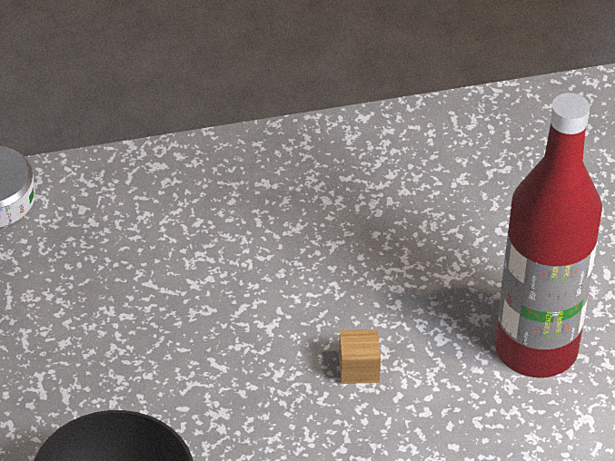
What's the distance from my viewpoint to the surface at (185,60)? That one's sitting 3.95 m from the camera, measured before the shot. 3.95 m
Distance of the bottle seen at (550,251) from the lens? approx. 2.14 m
